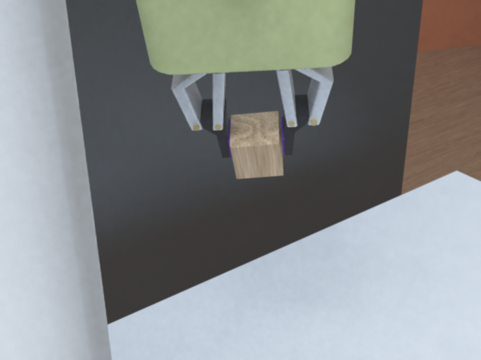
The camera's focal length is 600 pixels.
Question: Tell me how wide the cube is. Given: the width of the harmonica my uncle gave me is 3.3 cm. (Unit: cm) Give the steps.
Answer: Distance from the camera ≈ 41.3 cm
Endpoints: (230, 147), (281, 143)
Span in the image = √((281 - 230)² + (147 - 143)²) = 51 px
Actual span = distance from the camera × span in the image / focal length = 41.3 × 51 / 600 = 3.5 cm
